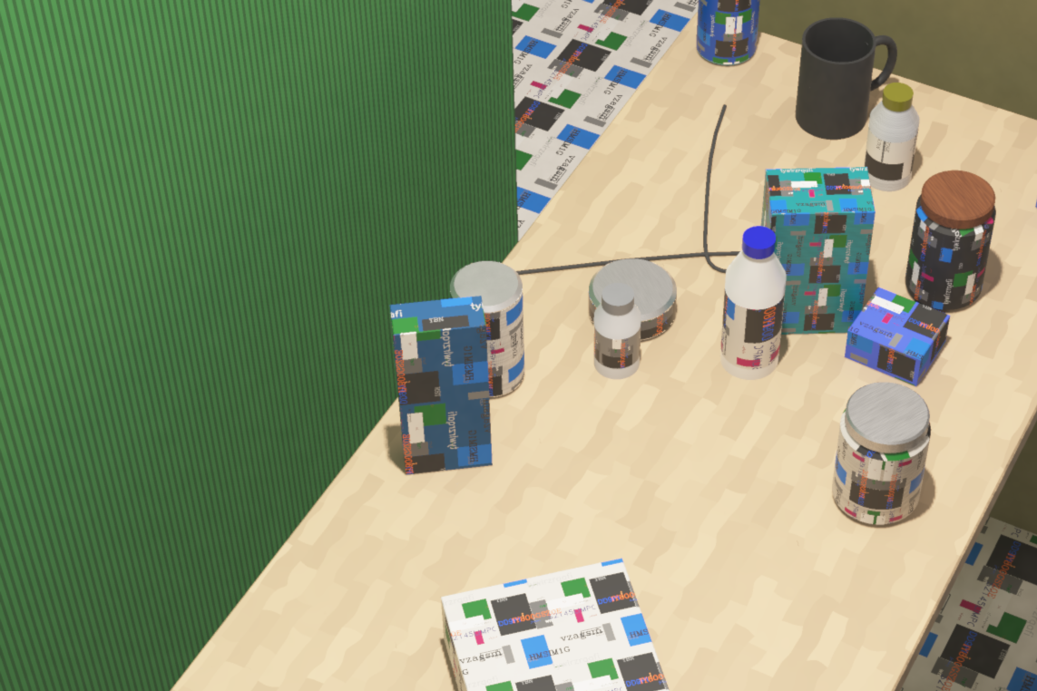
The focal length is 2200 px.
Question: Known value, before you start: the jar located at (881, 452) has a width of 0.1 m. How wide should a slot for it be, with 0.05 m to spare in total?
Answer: 0.15 m

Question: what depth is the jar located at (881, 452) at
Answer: 2.48 m

